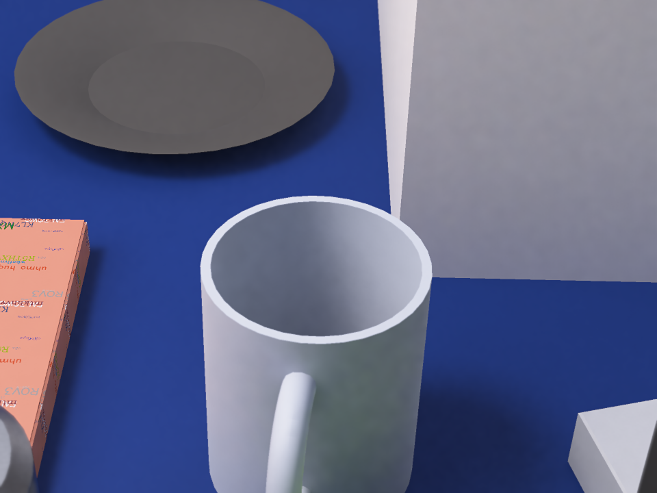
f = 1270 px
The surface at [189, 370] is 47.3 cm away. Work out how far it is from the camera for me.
47.3 cm
